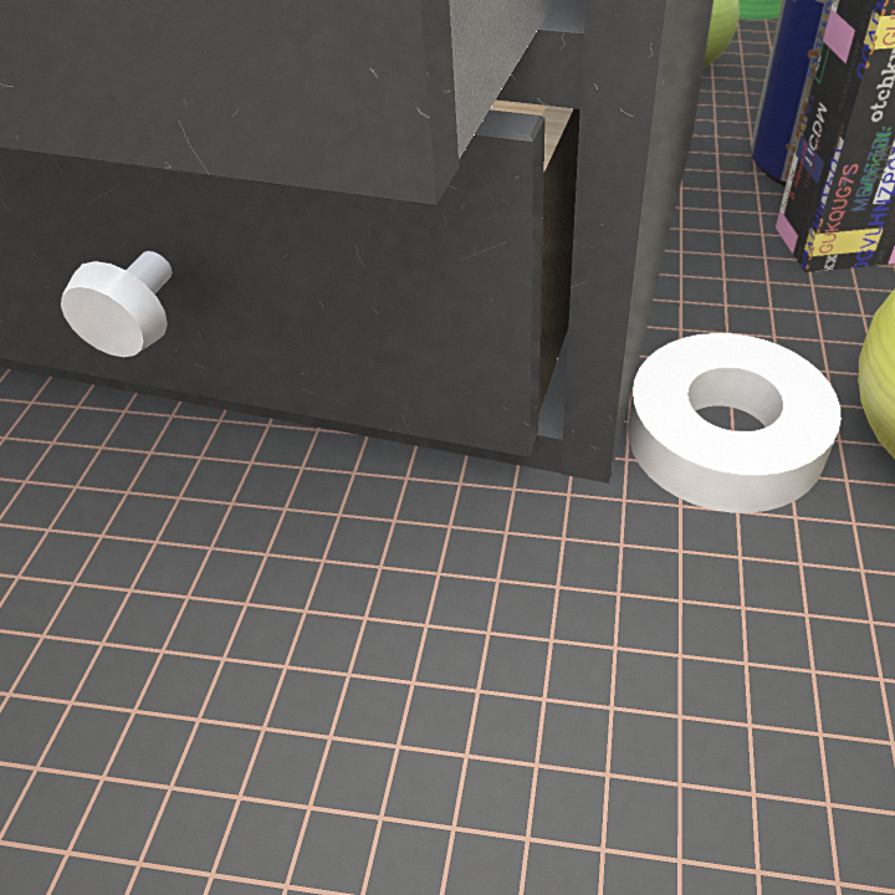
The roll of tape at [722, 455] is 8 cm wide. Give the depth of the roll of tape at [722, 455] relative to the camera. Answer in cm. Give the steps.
Physical size ≈ 8.0 cm, as given
Endpoints: (631, 406), (832, 440)
Apparent size = sqrt((832 - 631)^2 + (440 - 406)^2) = 204 px
Focal length ≈ 840 px
Distance from the camera = focal length * physical size / apparent size = 840 * 8.0 / 204 = 32.9 cm
